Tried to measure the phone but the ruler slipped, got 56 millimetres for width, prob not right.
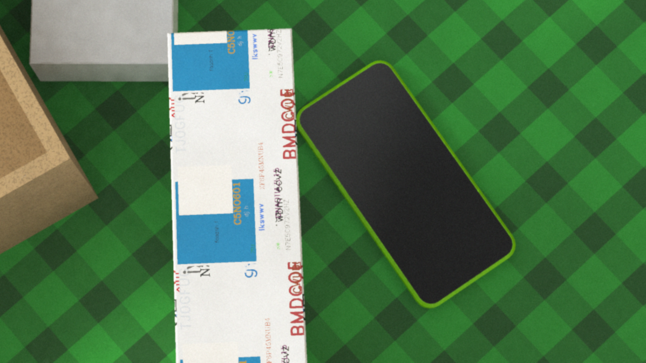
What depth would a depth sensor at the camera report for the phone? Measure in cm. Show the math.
Actual size ~ 6.9 cm
Opposite edges: (357, 216), (452, 150)
Size in the image = sqrt((452 - 357)**2 + (216 - 150)**2) = 116 px
Focal length ~ 1360 px
Depth = focal length * actual size / size in the image = 1360 * 6.9 / 116 = 80.9 cm
